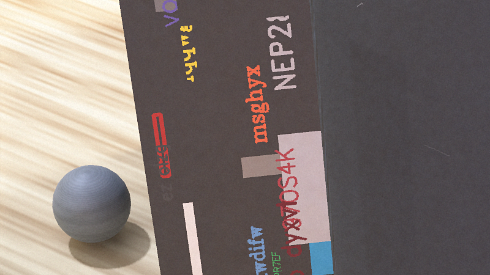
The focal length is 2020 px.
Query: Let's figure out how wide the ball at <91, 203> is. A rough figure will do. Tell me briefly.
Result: My estimate is 3 cm.
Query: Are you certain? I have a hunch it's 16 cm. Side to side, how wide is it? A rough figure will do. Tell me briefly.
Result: The ball at <91, 203>: about 3 cm.
